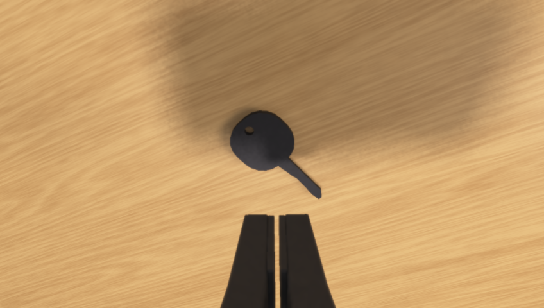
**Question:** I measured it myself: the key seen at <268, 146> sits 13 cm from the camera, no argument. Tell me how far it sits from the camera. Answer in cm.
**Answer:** 13 cm

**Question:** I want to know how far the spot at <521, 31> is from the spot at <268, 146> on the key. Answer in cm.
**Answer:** 10 cm

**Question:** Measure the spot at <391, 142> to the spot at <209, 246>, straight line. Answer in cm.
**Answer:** 10.5 cm

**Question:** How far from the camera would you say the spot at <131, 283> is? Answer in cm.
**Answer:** 18.1 cm

